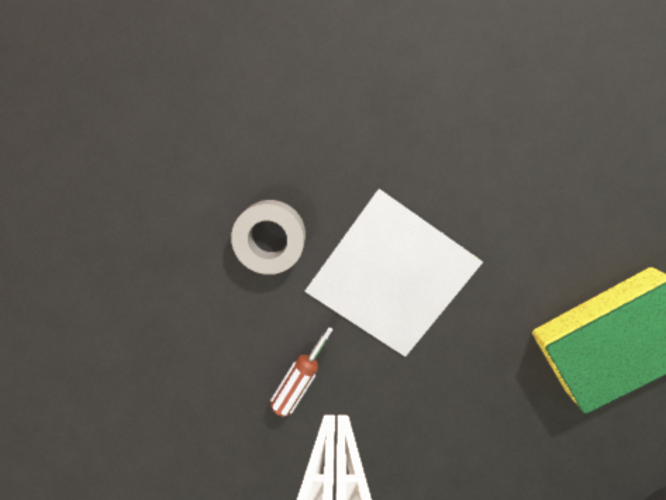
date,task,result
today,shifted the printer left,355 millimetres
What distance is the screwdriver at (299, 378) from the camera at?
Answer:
roughly 404 millimetres
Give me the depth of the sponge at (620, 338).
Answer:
roughly 373 millimetres
